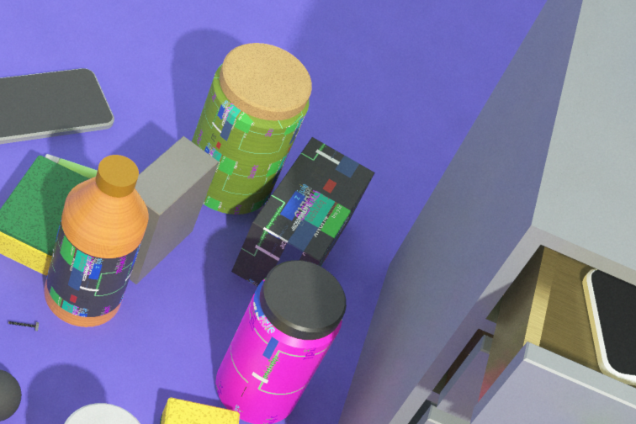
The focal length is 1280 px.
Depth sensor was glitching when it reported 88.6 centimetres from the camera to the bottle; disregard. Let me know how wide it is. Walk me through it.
Depth ~ 98.0 cm
Opposite edges: (58, 229), (138, 251)
Size in the image = sqrt((138 - 58)**2 + (251 - 229)**2) = 83 px
Physical size = depth * size in the image / focal length = 98.0 * 83 / 1280 = 6.4 cm
